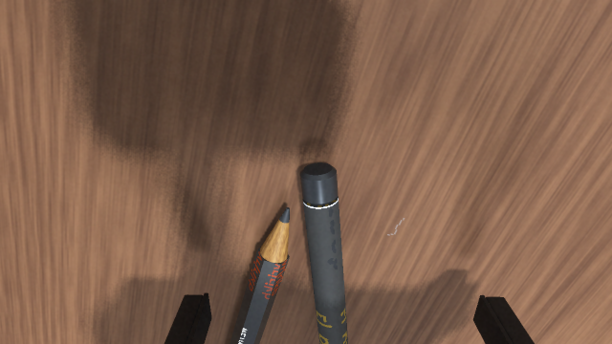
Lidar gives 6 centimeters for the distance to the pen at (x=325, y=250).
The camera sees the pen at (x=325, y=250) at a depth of 6 centimeters.
